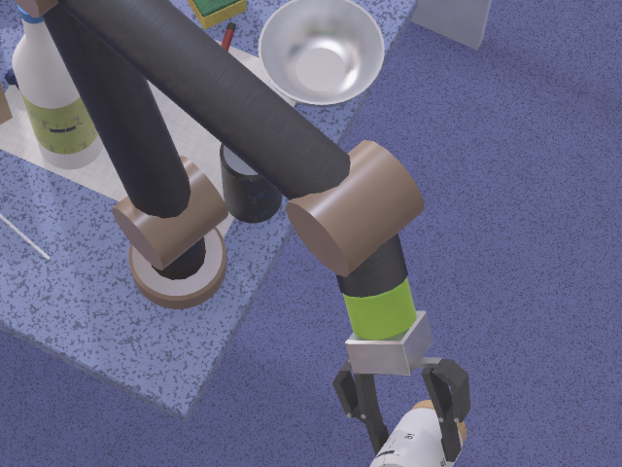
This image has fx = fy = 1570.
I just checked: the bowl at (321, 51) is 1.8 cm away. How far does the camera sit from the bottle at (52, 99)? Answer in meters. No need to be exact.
1.6 m
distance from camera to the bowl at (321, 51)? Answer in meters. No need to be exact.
It looks closer to 1.8 m, so I'd double-check that 1.8 cm.
